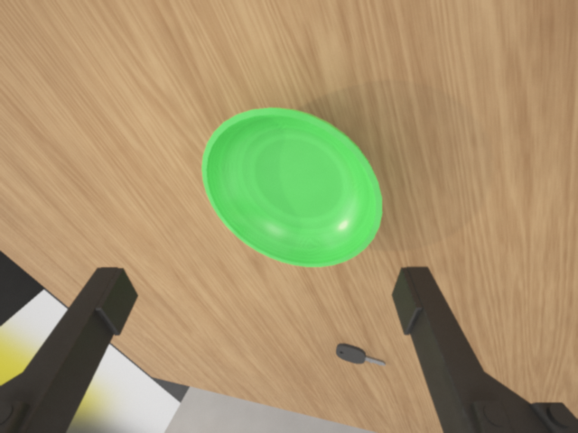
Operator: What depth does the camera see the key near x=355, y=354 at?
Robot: Roughly 28.1 cm.
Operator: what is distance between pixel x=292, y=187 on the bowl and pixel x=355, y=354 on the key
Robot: Roughly 19 cm.
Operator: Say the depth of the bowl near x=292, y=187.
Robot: Roughly 18.1 cm.
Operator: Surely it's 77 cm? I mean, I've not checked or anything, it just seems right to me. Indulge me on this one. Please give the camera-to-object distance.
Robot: Roughly 18.1 cm.
